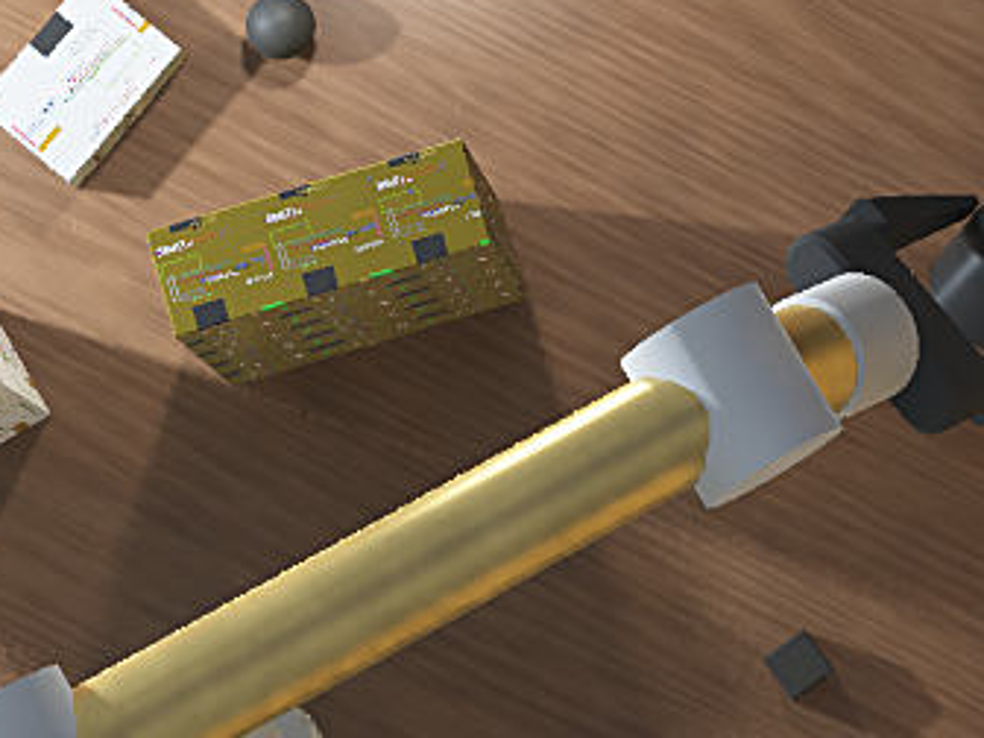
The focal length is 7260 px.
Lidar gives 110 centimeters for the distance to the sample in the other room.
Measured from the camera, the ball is 414 centimeters away.
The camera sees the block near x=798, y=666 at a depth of 409 centimeters.
